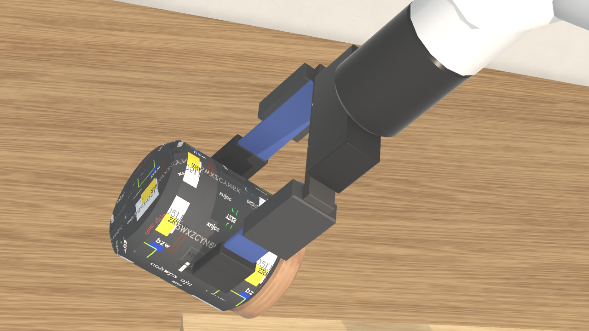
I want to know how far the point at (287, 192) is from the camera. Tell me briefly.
760 millimeters.

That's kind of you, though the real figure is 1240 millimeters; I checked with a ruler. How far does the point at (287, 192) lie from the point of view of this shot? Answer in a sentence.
That's given as 1240 millimeters.

